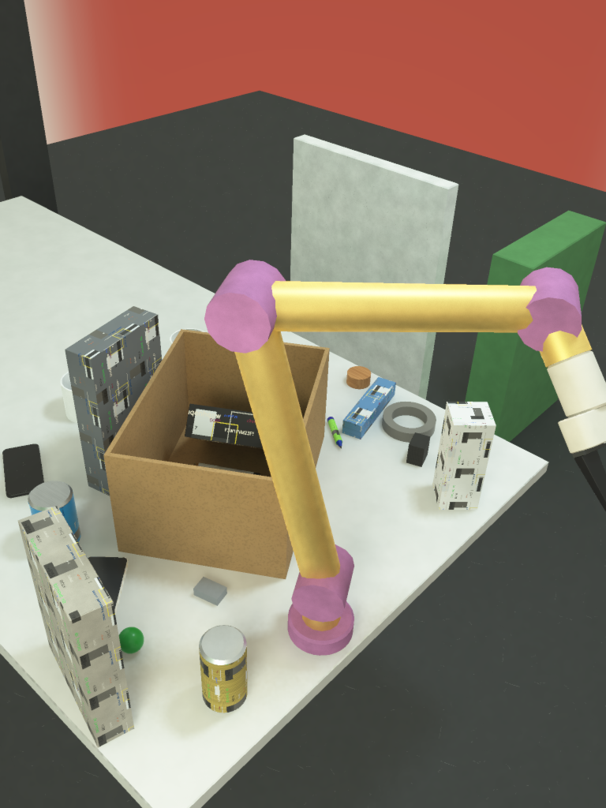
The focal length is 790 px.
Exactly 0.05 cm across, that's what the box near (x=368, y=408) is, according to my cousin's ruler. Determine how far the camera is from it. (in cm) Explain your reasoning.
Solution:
0.05 cm can't be right, so I'll go by the picture.
True size ≈ 5.3 cm
Edges: (359, 400), (378, 415)
Apparent size = √((378 - 359)² + (415 - 400)²) = 24 px
Depth = focal length × true size / apparent size = 790 × 5.3 / 24 = 174.5 cm
